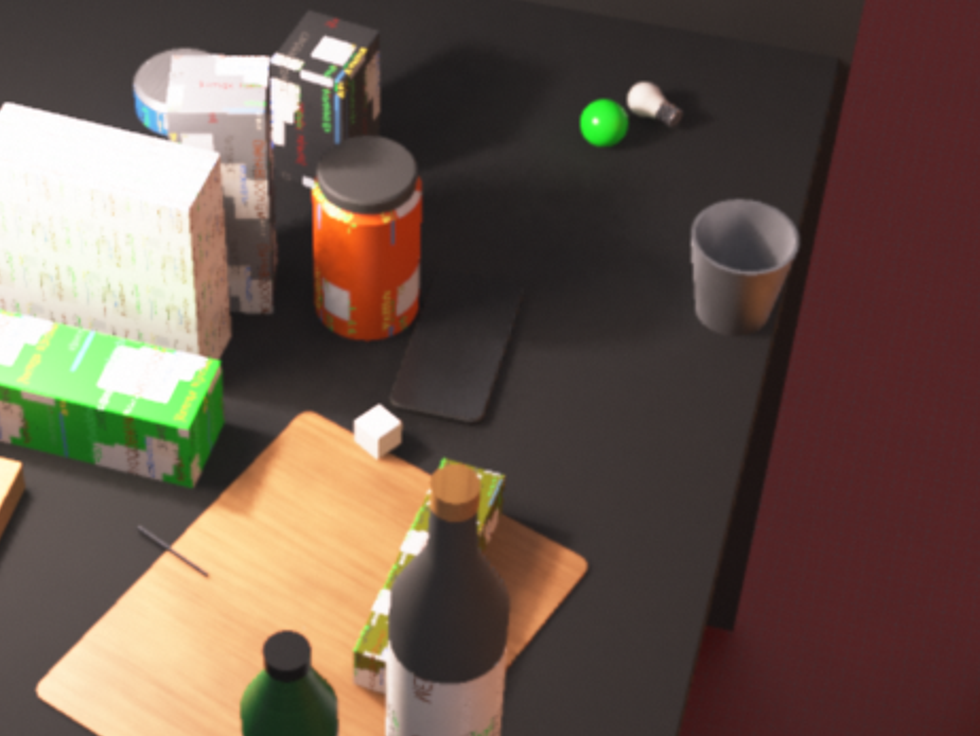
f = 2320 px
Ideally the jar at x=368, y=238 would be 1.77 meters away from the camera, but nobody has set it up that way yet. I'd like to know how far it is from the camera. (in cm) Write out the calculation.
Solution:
Real span ≈ 8.0 cm
Opposite edges: (315, 237), (418, 237)
Apparent span = 418 - 315 = 103 px
Distance from the camera = focal length · real span / apparent span = 2320 · 8.0 / 103 = 180.2 cm
